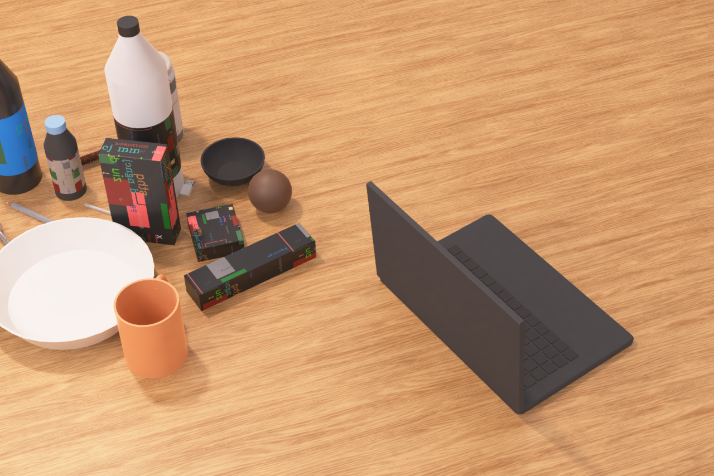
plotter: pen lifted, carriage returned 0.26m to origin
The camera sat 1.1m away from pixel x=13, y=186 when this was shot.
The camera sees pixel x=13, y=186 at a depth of 1.1m.
